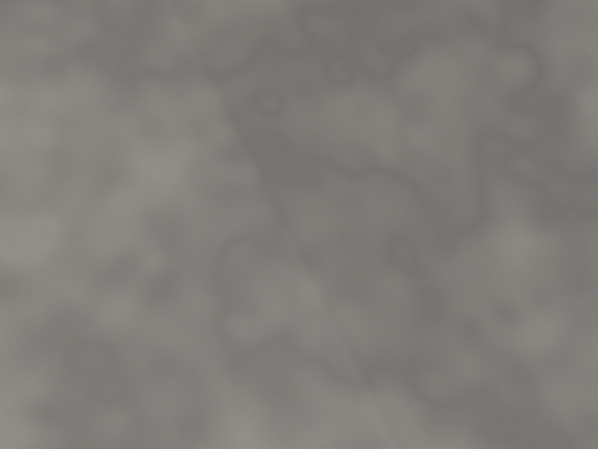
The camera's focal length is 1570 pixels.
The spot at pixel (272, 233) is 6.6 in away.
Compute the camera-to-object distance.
6.6 in
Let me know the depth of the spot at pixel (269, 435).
6.2 in
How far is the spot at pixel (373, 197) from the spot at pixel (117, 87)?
1.2 in
